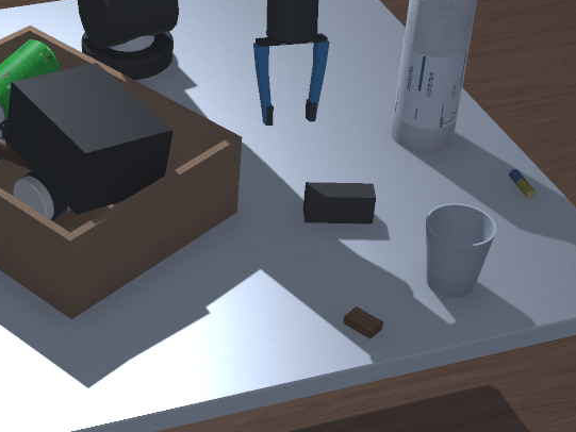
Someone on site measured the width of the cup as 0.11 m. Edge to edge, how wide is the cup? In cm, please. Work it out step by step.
Physical span = 11.0 cm (from the question)
So the width is 11.0 cm.
